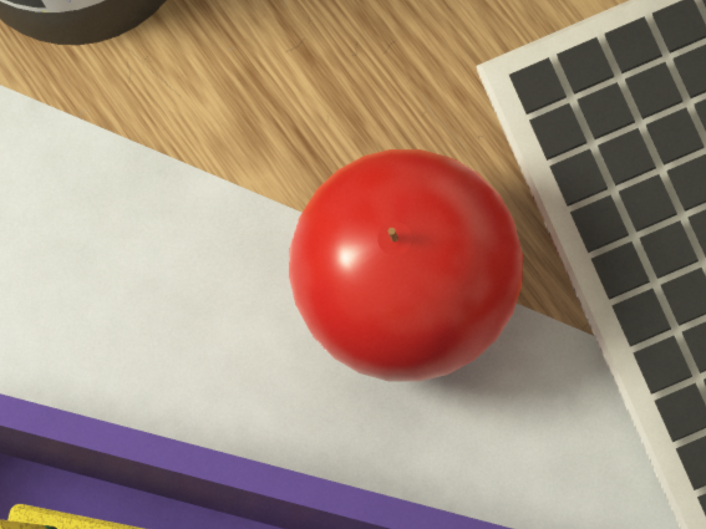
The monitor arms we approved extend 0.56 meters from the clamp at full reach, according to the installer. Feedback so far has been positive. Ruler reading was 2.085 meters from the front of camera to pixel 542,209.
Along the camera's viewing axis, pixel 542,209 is 2.085 meters out.
